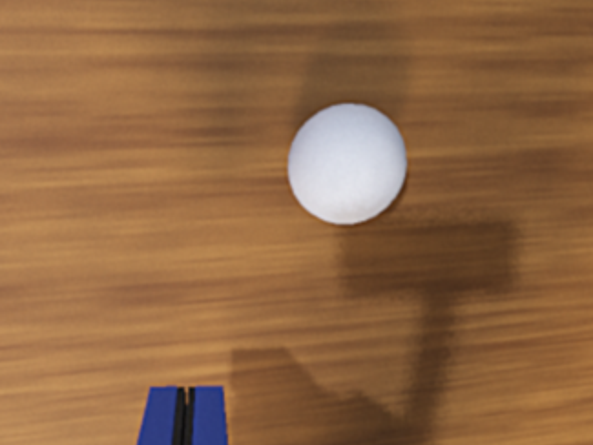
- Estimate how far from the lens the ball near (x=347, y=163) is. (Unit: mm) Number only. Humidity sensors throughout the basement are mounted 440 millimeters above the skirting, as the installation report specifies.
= 188
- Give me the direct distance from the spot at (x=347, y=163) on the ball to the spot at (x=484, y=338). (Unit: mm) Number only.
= 130
